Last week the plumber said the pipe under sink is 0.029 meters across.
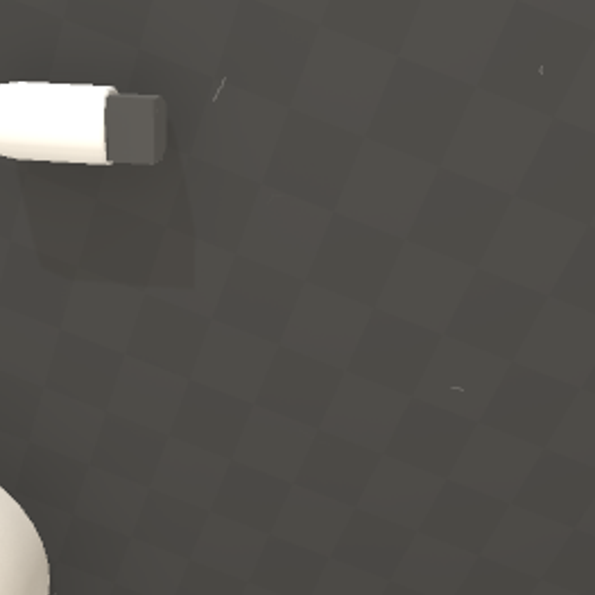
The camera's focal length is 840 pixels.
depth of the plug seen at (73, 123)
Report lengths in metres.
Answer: It's roughly 0.18 meters from the lens.
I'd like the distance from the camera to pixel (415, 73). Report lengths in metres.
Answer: That's 0.19 meters.
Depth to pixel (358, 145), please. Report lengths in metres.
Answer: I'd estimate 0.19 meters.
